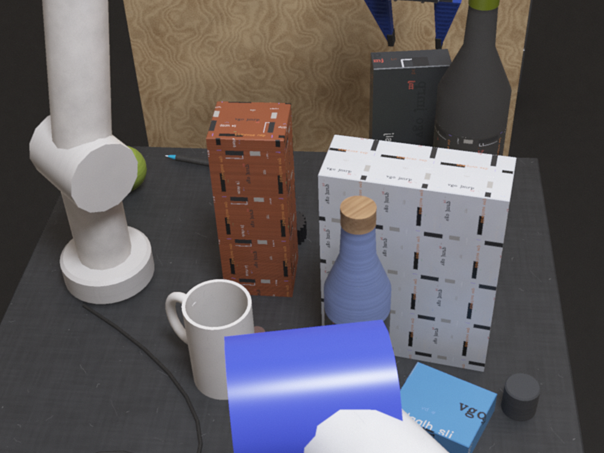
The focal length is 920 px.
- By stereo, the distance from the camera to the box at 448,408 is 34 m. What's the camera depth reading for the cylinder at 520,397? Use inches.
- About 33.5 inches from the camera.
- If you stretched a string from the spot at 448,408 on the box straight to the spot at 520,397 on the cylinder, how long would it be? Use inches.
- 2.6 inches
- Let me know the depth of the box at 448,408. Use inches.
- About 33.6 inches, going by the photo. Is 34 m a typo?
